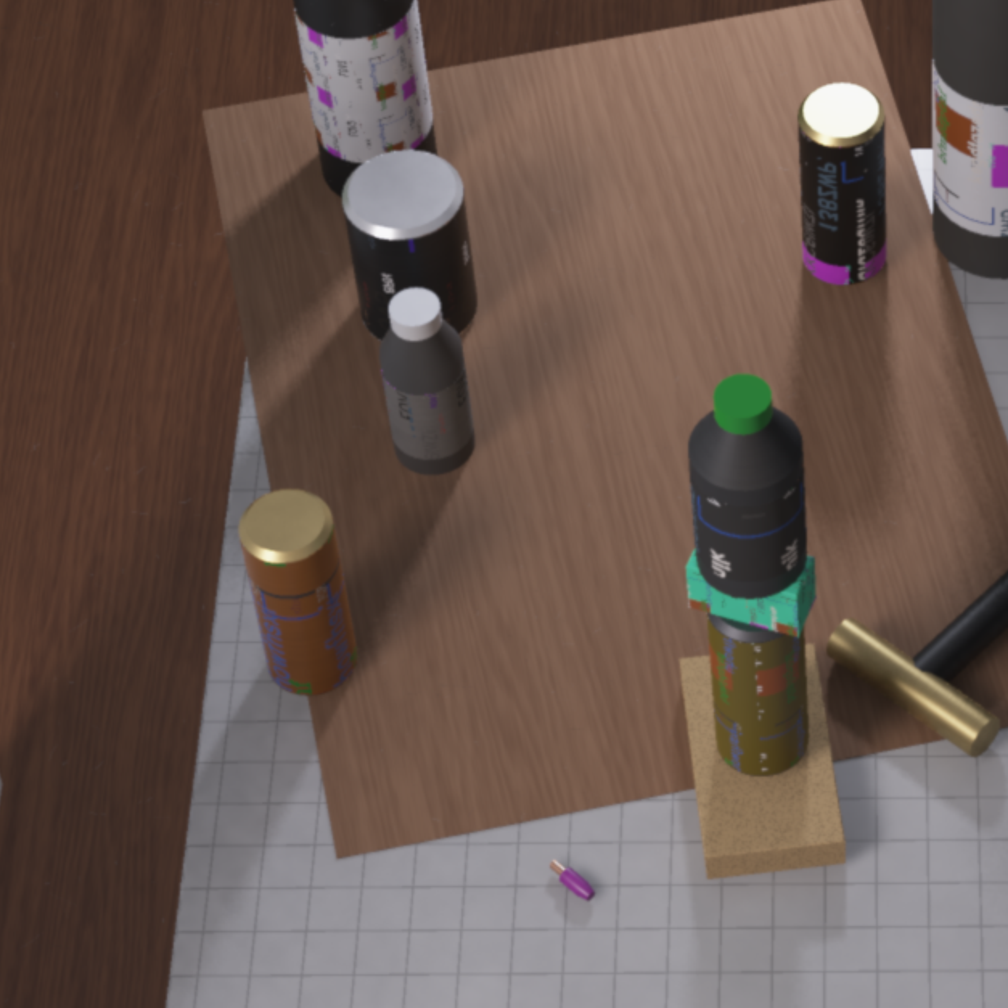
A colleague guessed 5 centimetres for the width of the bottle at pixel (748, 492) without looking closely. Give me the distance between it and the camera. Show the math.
True size ≈ 5.8 cm
Edge pixels: (691, 488), (803, 483)
Size in the image = sqrt((803 - 691)^2 + (488 - 483)^2) = 112 px
Focal length ≈ 4060 px
Distance = focal length * true size / size in the image = 4060 * 5.8 / 112 = 210.2 cm
